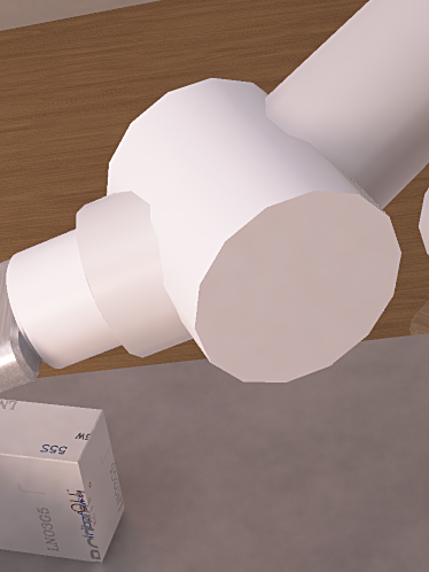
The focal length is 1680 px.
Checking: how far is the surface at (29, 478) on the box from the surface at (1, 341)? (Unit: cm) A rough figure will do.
27 centimetres
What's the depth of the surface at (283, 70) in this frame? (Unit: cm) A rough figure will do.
310 centimetres
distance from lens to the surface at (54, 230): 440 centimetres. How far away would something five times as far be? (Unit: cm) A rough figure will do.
2200 centimetres
